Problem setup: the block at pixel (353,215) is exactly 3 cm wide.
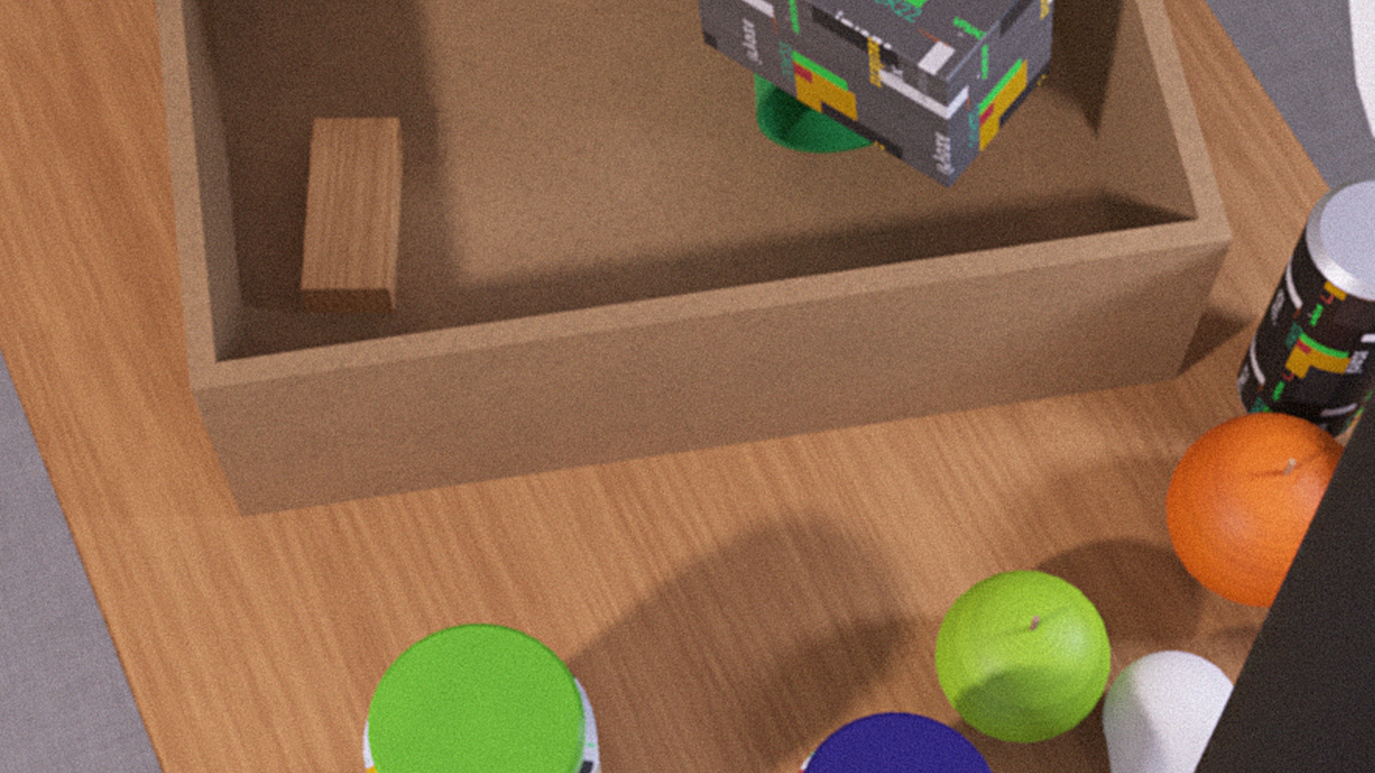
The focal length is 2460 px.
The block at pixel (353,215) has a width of 3 cm.
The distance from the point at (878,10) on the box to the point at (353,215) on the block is 19.2 cm.
